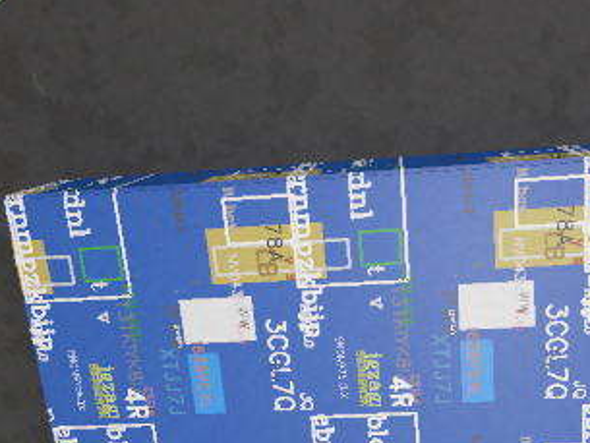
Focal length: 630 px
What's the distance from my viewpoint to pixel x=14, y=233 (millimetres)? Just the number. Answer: 164
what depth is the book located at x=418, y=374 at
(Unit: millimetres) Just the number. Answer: 156
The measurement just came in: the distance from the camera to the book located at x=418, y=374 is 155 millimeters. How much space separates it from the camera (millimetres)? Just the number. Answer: 155
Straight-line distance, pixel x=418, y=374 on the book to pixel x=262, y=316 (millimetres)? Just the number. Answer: 42
